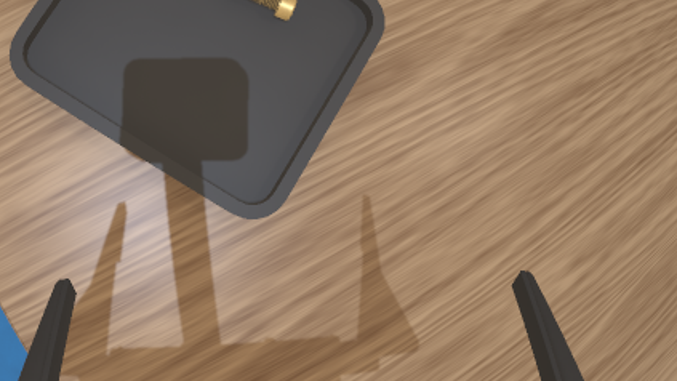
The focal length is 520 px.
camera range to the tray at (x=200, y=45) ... 24 cm
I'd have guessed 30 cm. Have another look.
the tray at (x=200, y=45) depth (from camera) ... 24 cm
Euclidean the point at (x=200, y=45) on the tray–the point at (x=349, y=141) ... 9 cm
